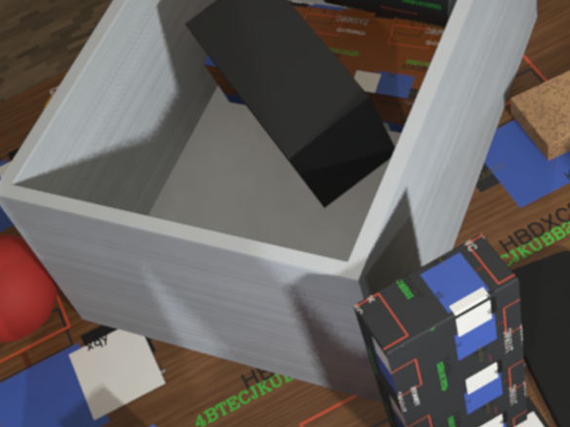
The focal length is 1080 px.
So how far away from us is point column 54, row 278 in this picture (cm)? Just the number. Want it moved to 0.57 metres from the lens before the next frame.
79.9

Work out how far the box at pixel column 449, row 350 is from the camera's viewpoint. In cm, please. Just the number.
60.2

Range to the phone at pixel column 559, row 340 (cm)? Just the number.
74.6

